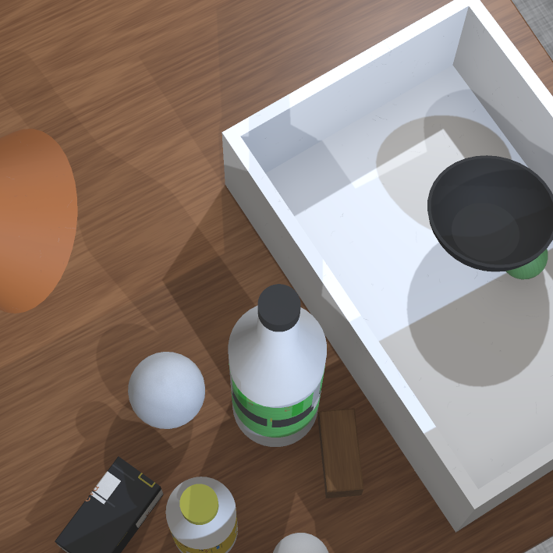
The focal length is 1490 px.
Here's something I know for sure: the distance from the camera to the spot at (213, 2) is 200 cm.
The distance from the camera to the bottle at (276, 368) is 153 cm.
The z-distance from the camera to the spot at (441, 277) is 187.7 cm.
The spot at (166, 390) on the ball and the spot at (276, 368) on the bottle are 24.7 cm apart.
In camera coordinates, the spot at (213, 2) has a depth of 200 cm.
